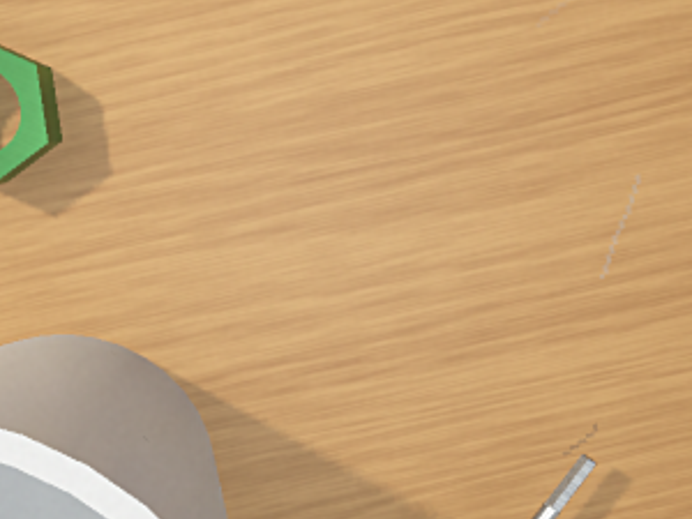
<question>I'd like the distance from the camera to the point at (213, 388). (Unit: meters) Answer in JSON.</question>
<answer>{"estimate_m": 0.163}</answer>
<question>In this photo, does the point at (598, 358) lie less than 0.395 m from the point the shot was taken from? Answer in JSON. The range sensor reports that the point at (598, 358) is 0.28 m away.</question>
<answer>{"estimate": true}</answer>
